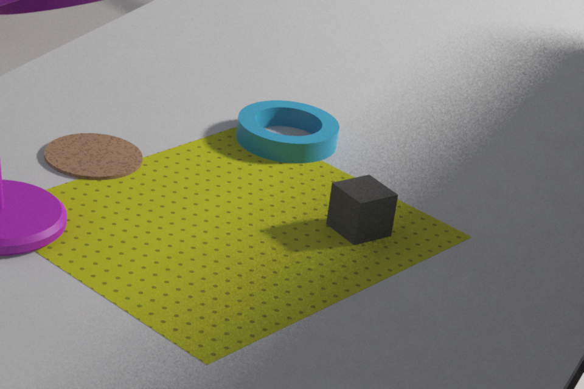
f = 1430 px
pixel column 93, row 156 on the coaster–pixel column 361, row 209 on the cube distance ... 0.306 meters
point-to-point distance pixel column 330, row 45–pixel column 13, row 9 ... 0.756 meters
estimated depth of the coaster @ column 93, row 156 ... 1.513 meters
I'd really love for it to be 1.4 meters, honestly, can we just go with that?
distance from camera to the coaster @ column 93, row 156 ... 1.513 meters
